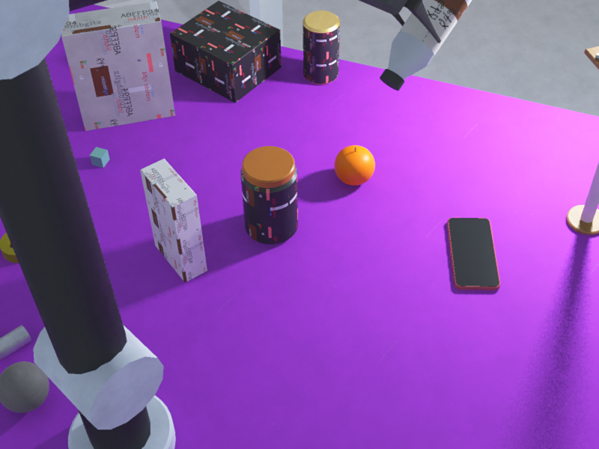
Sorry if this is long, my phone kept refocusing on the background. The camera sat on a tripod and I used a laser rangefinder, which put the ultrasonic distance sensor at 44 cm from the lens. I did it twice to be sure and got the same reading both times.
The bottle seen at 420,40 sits 111.7 cm from the camera.
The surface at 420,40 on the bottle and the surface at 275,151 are 30.6 cm apart.
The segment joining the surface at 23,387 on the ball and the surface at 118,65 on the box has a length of 58.5 cm.
